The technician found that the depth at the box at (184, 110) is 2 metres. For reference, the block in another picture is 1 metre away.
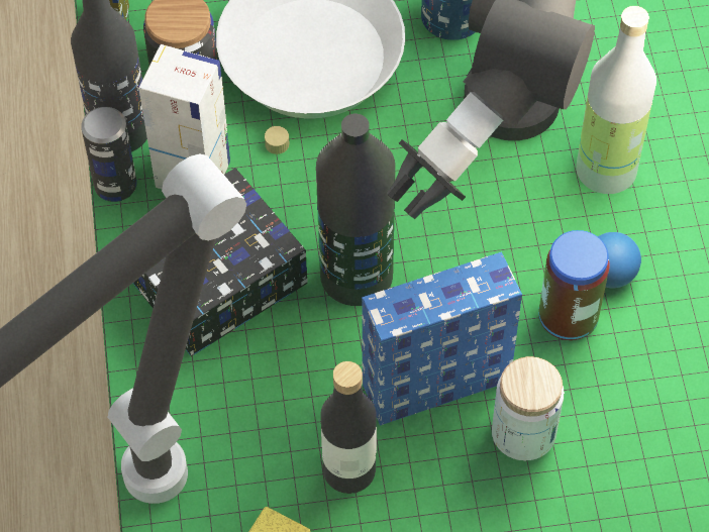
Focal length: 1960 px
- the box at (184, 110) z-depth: 2 metres
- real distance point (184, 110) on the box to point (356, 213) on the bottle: 0.22 metres
